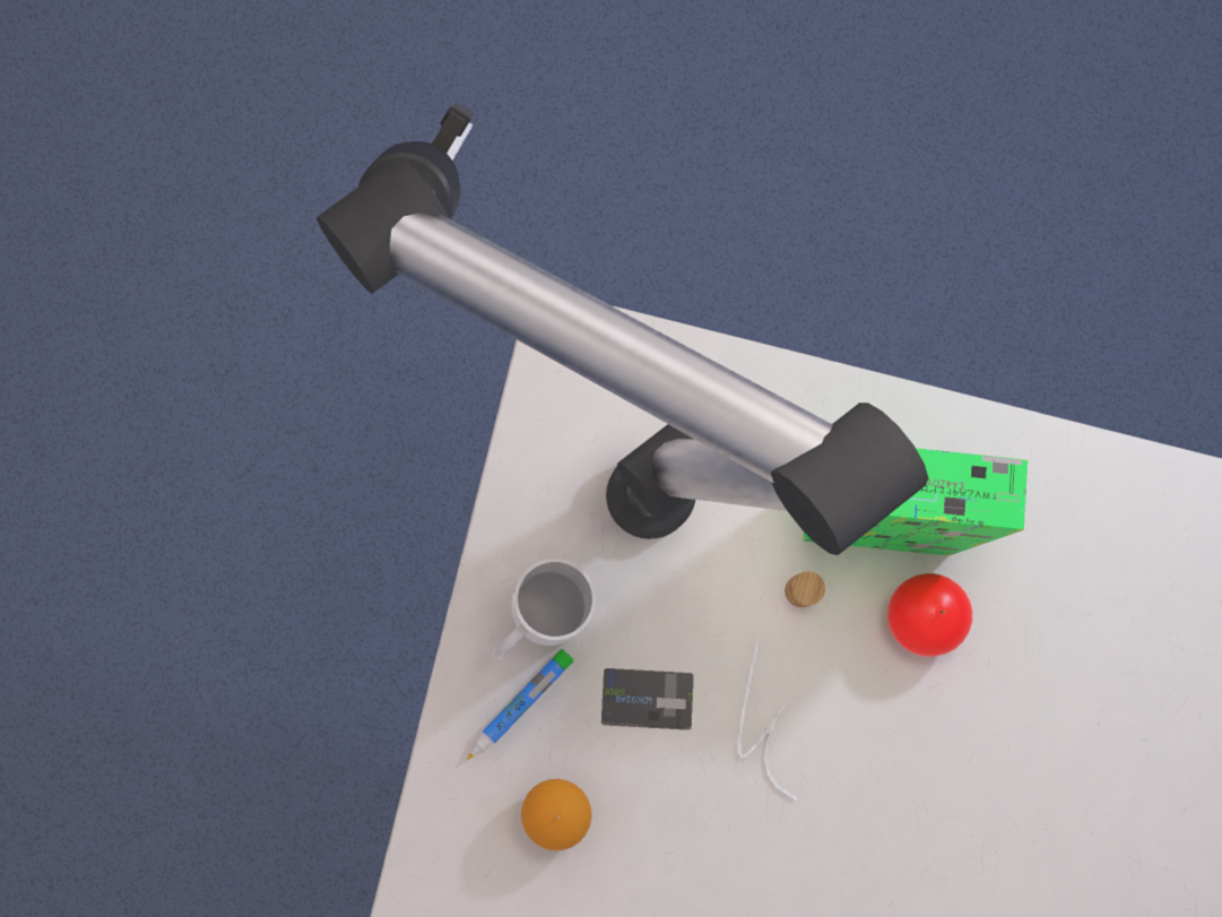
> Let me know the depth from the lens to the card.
1.54 m
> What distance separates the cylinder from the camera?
1.52 m
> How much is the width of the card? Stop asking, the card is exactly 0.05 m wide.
0.05 m
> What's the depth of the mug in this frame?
1.45 m
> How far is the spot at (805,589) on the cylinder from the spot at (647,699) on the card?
0.17 m
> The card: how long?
0.08 m
